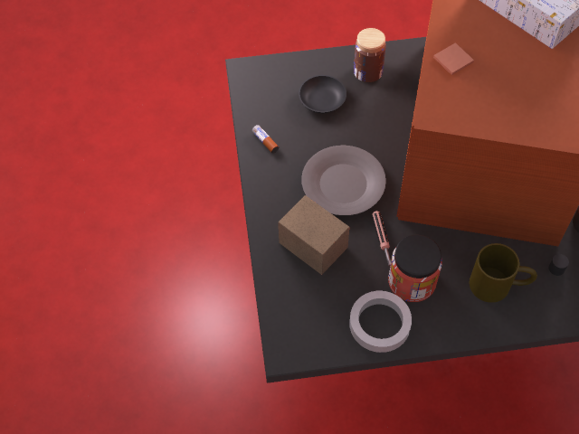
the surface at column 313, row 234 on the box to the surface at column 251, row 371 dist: 2.3 feet
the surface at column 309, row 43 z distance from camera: 8.8 feet
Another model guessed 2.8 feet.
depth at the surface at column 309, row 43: 8.8 feet
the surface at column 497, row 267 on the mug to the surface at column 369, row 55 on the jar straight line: 1.6 feet
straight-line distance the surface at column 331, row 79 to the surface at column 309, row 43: 3 feet
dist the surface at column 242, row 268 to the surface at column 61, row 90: 2.6 feet
